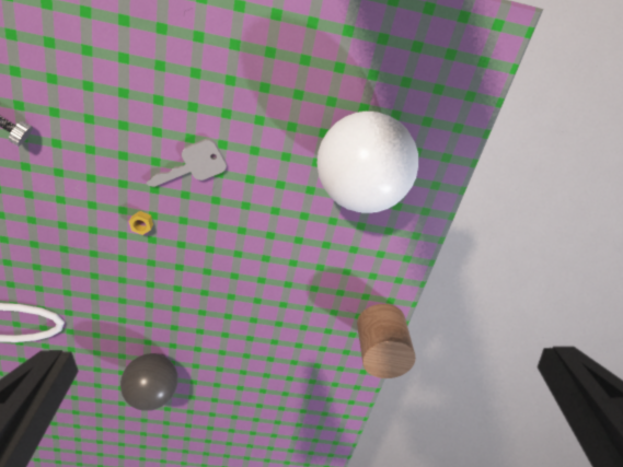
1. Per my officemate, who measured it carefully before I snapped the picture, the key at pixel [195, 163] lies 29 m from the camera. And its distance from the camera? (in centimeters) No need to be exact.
29 m can't be right. It looks like about 29 centimeters.
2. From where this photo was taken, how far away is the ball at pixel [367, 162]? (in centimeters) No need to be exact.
24 centimeters
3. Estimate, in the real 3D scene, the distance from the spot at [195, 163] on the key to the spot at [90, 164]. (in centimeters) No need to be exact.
7 centimeters
